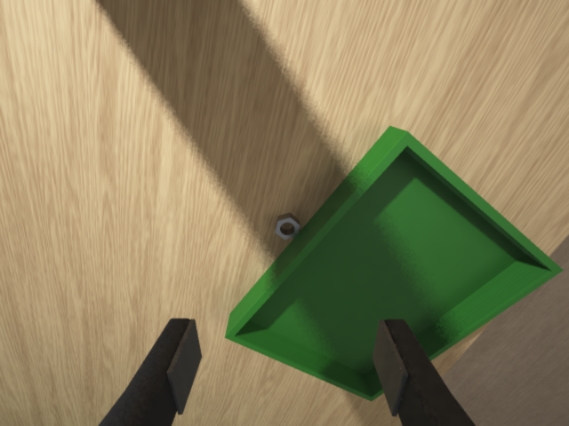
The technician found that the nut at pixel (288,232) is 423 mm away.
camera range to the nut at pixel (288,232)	423 mm
